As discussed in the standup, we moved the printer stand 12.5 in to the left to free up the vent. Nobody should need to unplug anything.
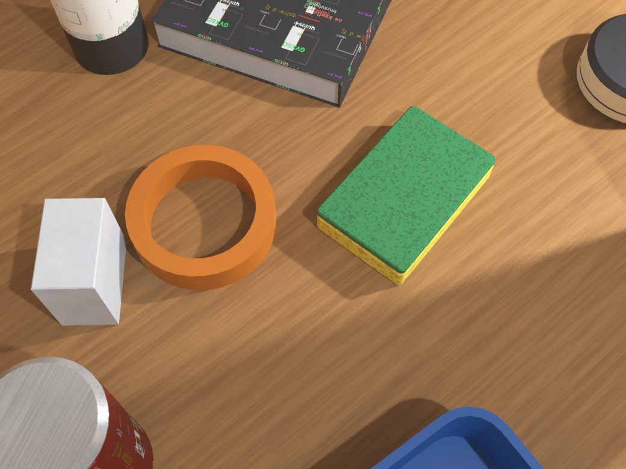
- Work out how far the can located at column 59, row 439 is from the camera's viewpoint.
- 14 in.
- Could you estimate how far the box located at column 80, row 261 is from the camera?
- 18 in.
